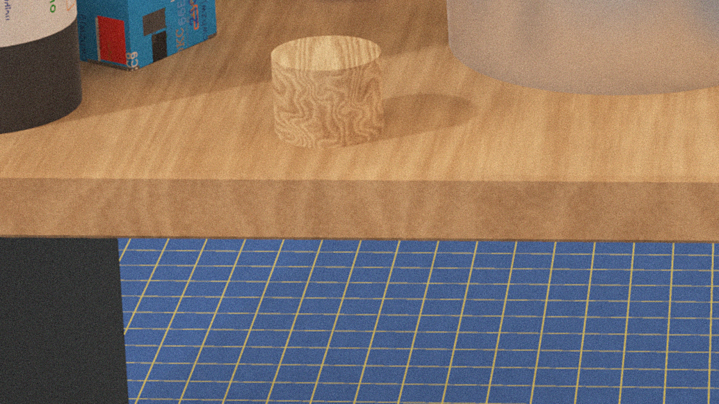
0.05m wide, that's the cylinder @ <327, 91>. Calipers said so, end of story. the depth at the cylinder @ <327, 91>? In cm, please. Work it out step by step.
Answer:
True span ≈ 5.0 cm (from the question)
Edge pixels: (272, 93), (382, 89)
Span in the image = √((382 − 272)² + (93 − 89)²) = 110 px
Focal length ≈ 3160 px
Distance = focal length × true span ÷ span in the image = 3160 × 5.0 ÷ 110 = 143.6 cm
